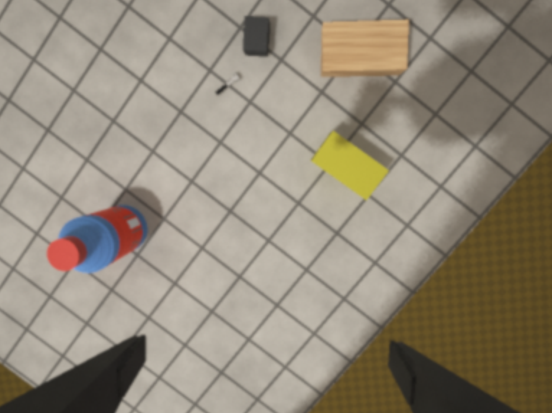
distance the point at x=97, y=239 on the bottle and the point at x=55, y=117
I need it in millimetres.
183 mm

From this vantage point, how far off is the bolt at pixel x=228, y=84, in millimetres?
405 mm

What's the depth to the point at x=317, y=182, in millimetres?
423 mm

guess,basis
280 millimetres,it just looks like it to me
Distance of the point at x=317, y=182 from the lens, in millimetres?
423 mm

